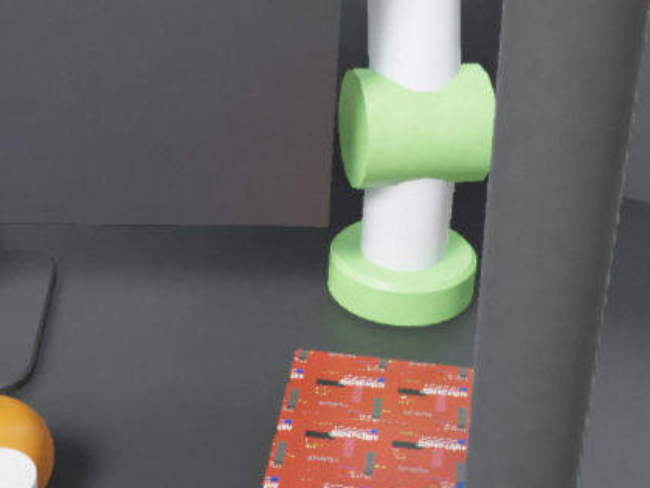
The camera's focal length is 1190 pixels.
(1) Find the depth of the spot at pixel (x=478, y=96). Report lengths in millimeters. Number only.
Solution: 778
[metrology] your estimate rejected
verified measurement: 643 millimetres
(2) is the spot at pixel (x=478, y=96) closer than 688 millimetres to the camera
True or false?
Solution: True.
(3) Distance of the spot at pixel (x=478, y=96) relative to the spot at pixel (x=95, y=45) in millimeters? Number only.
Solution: 206
